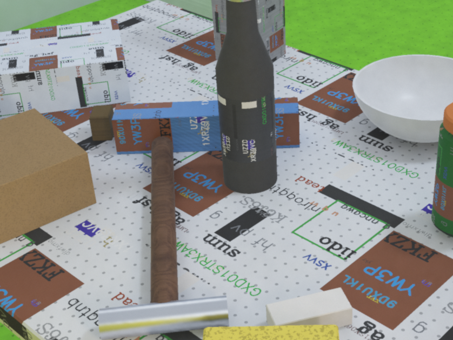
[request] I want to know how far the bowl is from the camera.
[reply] About 1.038 metres.
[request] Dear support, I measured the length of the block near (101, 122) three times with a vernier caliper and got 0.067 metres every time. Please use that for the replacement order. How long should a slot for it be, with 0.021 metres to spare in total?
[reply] 0.088 metres.
